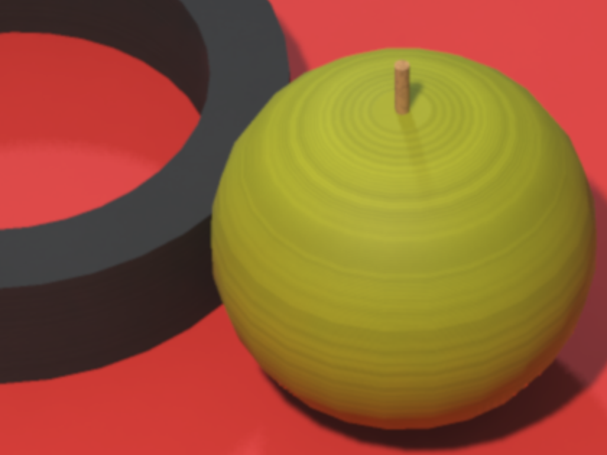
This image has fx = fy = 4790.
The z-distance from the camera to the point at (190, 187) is 0.837 metres.
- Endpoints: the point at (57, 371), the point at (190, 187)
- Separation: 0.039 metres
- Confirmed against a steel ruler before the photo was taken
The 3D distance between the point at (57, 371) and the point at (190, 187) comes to 0.039 metres.
